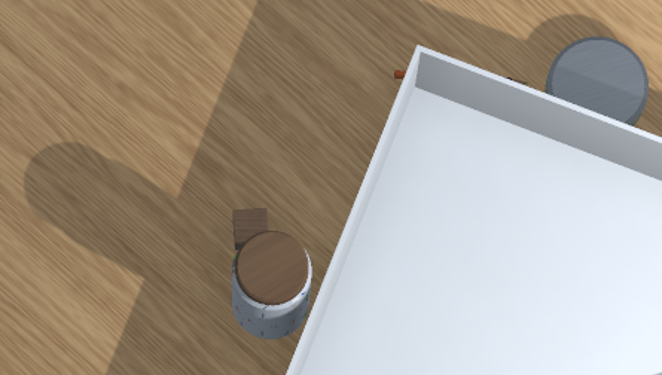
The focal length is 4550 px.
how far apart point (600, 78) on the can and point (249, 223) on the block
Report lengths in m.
0.32
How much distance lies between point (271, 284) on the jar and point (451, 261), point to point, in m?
0.21
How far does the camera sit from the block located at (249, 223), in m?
3.76
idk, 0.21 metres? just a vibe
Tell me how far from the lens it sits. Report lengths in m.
3.76
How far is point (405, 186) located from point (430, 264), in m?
0.07
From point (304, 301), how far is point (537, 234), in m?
0.23
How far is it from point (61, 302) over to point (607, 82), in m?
0.49
